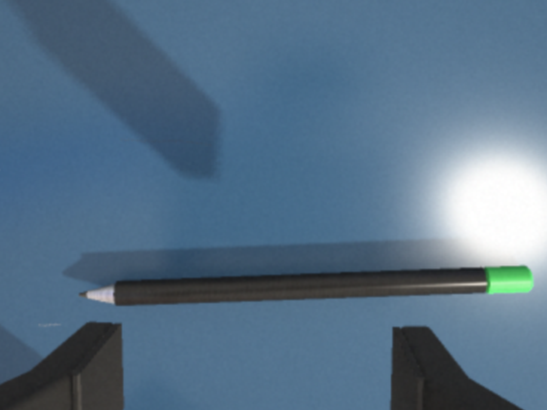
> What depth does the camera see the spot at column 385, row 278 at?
6.9 in
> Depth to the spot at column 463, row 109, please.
6.7 in
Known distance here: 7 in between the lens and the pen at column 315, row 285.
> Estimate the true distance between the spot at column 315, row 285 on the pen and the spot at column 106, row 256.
2.8 in
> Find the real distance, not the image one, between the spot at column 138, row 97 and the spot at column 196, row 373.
3.7 in
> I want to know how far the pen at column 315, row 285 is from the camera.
7 in
